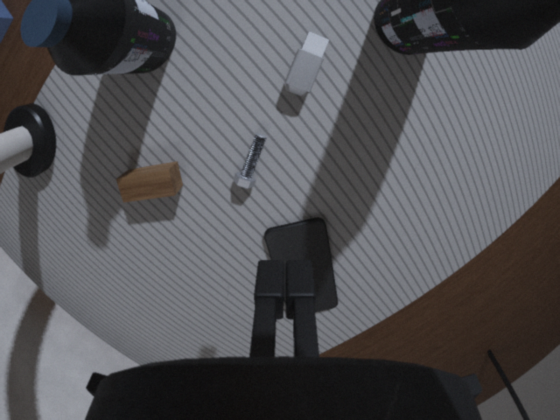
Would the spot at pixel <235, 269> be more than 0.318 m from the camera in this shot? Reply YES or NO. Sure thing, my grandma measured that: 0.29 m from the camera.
NO.
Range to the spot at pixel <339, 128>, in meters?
Roughly 0.227 m.
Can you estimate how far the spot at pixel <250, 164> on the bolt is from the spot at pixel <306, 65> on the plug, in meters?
Roughly 0.092 m.
